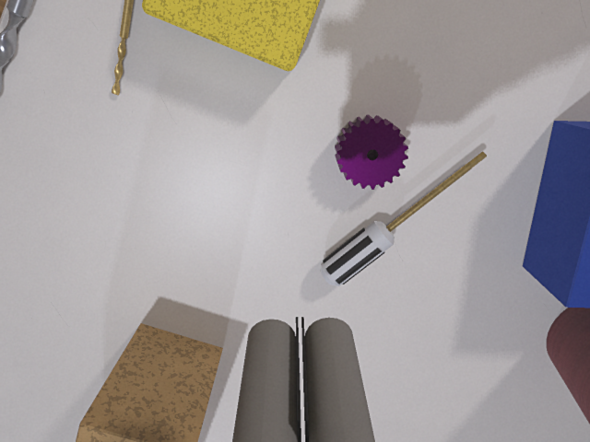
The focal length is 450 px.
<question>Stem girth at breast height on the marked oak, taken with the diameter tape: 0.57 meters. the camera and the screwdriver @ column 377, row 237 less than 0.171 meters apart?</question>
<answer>No</answer>
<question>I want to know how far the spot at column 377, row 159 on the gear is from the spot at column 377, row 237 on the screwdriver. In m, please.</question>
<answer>Between the spot at column 377, row 159 on the gear and the spot at column 377, row 237 on the screwdriver, the distance is 0.044 meters.</answer>
